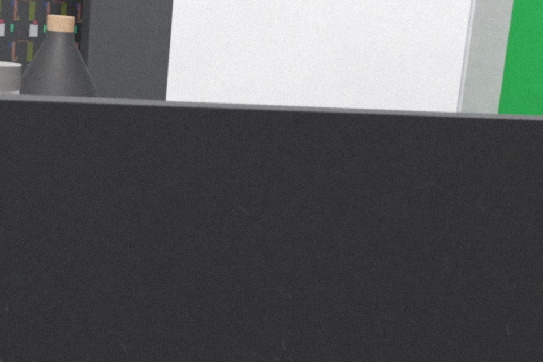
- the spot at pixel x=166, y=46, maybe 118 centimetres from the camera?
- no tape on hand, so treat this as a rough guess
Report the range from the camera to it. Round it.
roughly 432 centimetres
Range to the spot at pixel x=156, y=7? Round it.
roughly 426 centimetres
